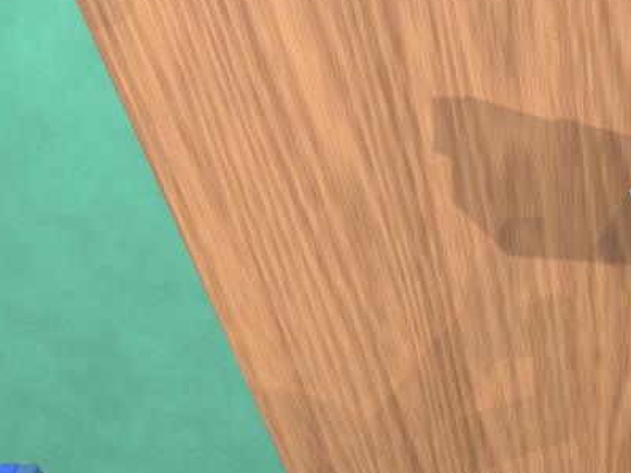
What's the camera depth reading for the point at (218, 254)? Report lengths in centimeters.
25.1
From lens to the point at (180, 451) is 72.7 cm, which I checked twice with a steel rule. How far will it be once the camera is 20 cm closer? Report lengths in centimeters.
52.7
